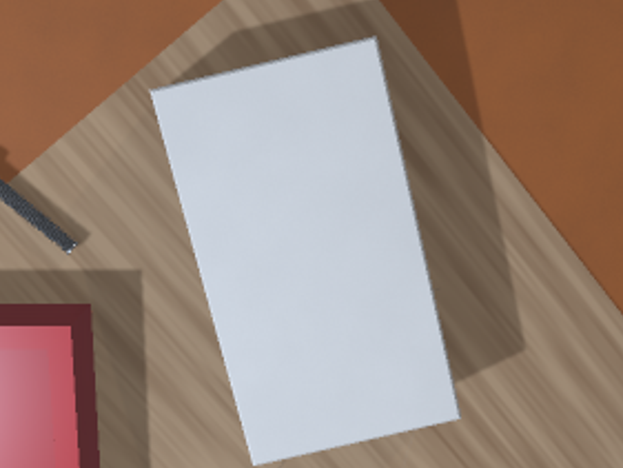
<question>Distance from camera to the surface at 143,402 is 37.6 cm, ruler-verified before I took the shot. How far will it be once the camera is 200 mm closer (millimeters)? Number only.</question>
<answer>176</answer>
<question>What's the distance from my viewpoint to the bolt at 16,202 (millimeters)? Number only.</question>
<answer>358</answer>
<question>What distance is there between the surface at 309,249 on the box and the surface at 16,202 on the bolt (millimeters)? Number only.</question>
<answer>103</answer>
